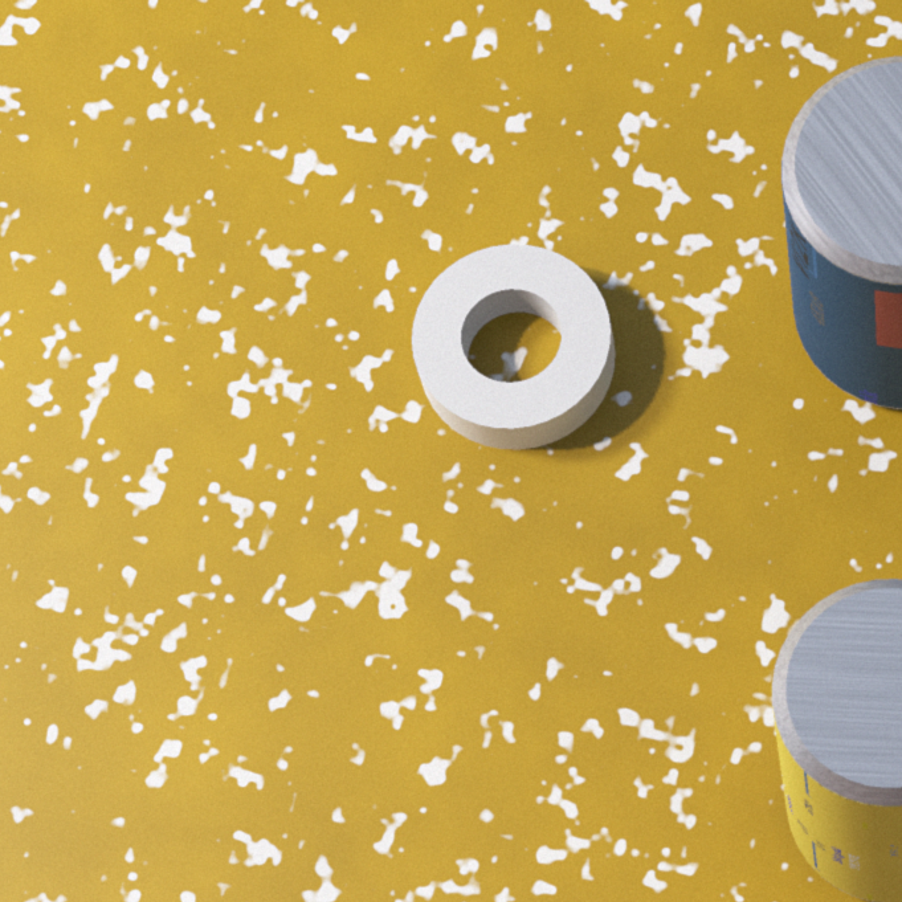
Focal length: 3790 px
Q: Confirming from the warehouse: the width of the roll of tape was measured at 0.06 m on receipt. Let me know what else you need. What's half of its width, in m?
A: 0.03 meters
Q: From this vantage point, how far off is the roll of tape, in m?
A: approx. 1.16 meters
